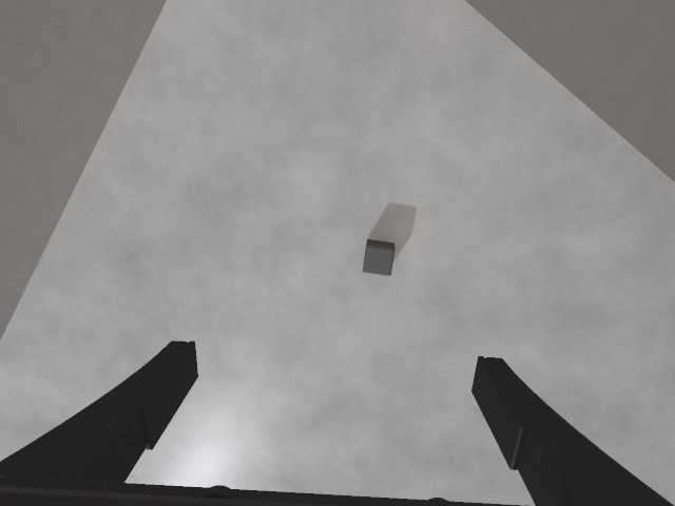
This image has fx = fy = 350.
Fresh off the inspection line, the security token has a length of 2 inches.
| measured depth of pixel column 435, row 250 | 11 inches |
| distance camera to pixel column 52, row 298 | 13 inches |
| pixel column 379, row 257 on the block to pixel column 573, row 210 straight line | 6 inches |
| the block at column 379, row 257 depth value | 11 inches |
